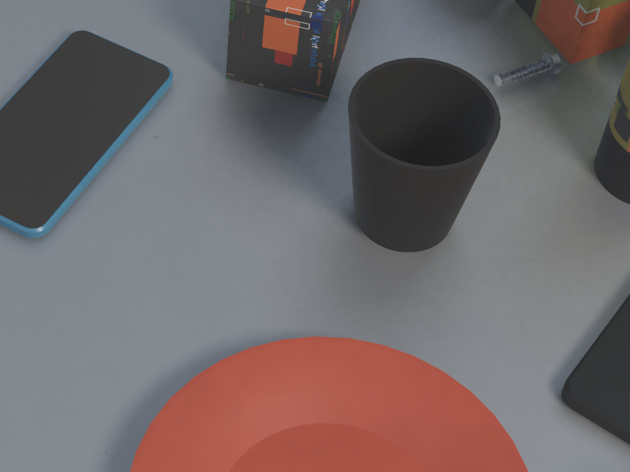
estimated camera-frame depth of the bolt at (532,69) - 98 cm
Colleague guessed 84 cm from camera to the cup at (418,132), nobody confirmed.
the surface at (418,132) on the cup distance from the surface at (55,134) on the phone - 22 cm
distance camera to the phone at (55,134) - 91 cm
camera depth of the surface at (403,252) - 89 cm
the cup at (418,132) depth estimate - 90 cm
